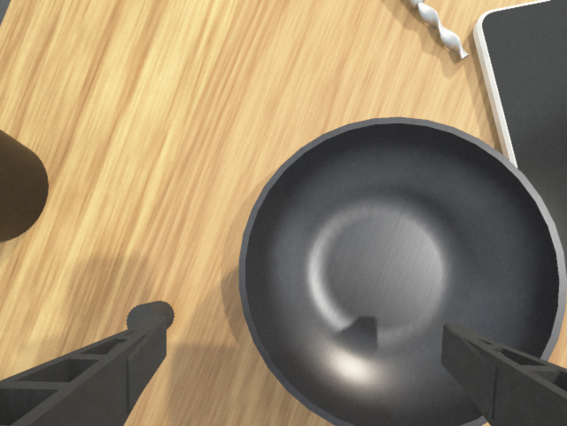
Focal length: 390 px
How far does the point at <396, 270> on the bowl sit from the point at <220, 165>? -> ~11 cm.
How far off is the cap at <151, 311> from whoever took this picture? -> ~19.1 cm.
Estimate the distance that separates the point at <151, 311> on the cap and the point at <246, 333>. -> ~5 cm.
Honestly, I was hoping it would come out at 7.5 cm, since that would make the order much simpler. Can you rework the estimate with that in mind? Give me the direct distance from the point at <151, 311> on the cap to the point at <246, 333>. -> ~5 cm.
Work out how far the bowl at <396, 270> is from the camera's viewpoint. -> ~20 cm.
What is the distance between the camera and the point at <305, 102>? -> ~22.1 cm.
